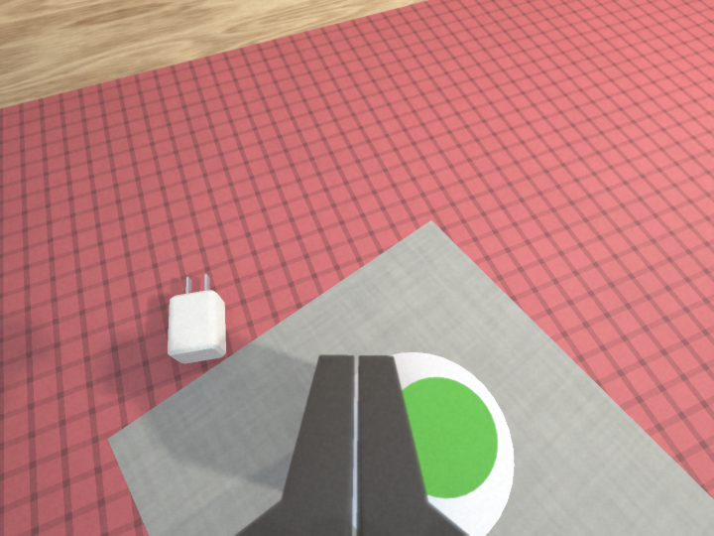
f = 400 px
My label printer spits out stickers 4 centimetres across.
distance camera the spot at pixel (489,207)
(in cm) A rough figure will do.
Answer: 33 centimetres.
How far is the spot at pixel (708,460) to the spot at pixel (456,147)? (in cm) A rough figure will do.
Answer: 28 centimetres.
